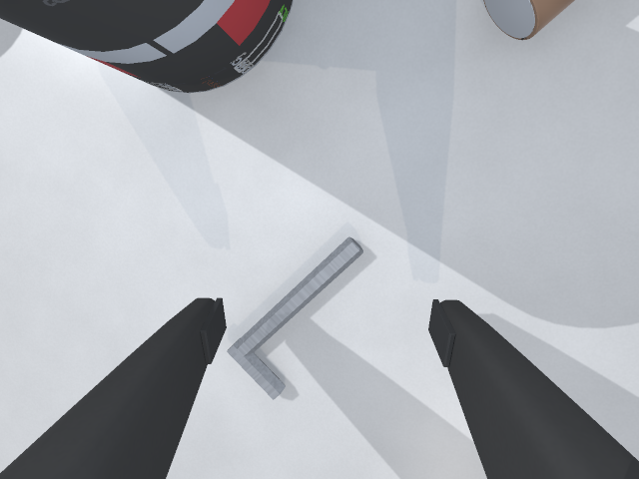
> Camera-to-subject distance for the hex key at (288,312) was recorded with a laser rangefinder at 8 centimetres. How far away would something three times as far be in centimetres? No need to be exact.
It works out to 24 centimetres.
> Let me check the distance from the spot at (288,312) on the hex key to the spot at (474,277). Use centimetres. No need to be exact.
Straight line: 4 centimetres.
